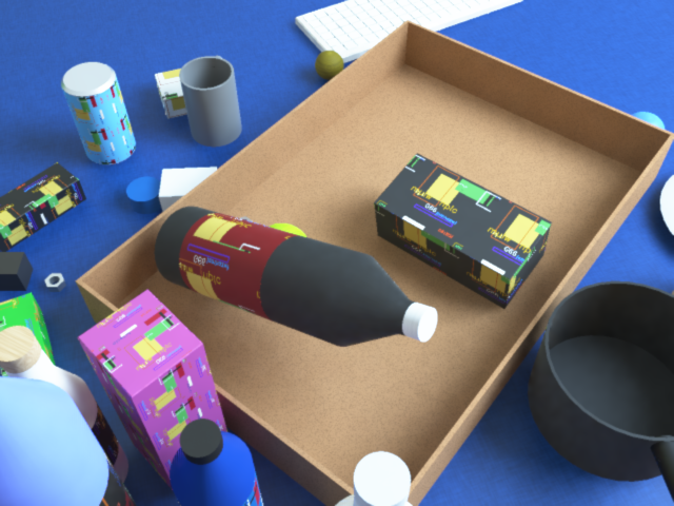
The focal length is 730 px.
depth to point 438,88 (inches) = 41.9
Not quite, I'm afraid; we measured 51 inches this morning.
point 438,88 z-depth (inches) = 51
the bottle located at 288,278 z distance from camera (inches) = 31.5
